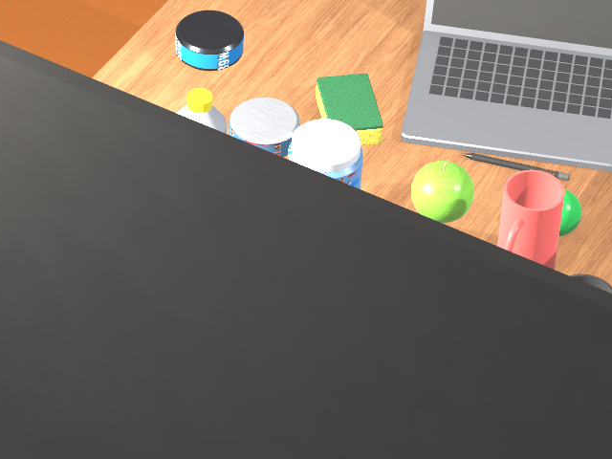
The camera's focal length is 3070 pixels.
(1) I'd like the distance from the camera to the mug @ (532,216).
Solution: 3.49 meters
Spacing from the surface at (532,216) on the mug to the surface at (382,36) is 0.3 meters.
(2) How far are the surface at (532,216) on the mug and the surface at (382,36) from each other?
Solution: 0.3 meters
